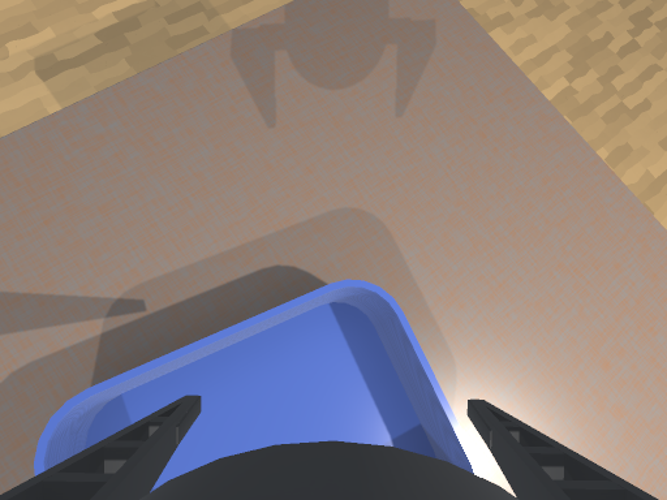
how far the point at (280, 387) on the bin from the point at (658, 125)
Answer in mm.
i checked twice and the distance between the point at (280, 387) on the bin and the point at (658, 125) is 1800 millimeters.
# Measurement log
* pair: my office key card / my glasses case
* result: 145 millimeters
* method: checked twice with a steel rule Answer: 1800 millimeters
